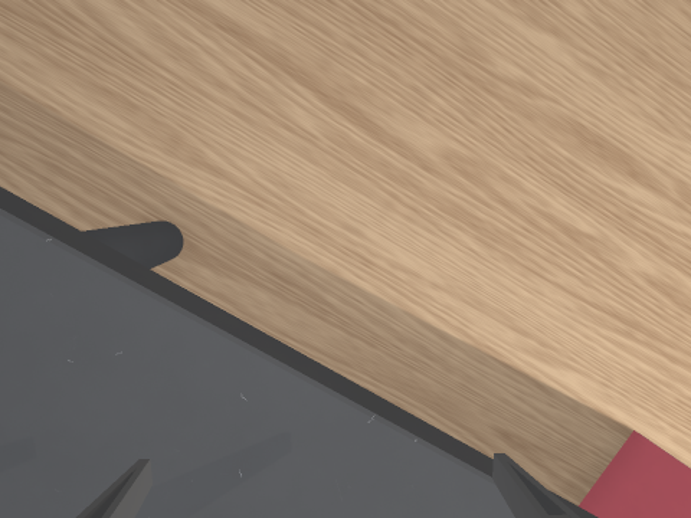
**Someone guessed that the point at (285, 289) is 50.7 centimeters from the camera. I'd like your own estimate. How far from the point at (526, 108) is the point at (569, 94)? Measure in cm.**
9.9 centimetres

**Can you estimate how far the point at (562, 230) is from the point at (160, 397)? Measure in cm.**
97.1 centimetres

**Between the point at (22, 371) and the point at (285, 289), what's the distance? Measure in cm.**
72.4 centimetres

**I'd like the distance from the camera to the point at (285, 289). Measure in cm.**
89.9 centimetres

